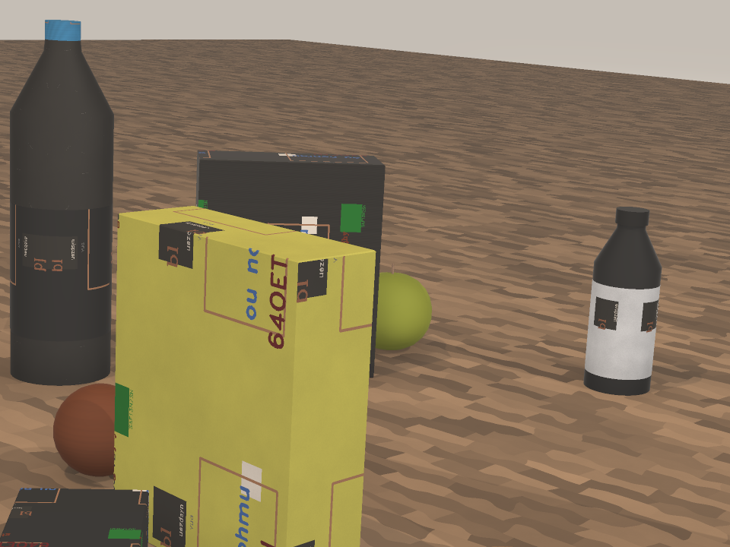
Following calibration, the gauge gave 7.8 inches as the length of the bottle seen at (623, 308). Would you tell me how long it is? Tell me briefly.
The stated value is 7.8 inches.
